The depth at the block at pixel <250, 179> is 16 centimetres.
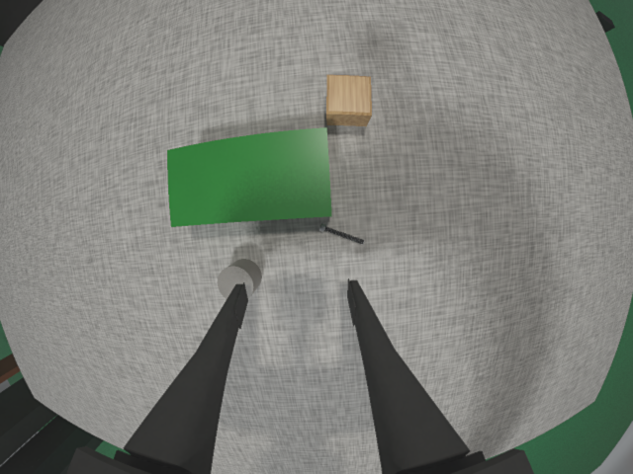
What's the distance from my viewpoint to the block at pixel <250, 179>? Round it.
16 centimetres

